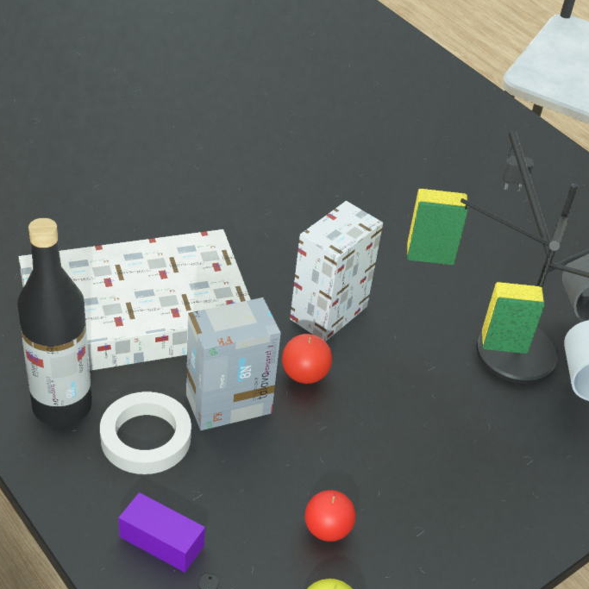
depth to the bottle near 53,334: 1.25 m
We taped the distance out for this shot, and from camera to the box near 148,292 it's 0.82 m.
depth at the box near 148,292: 0.82 m
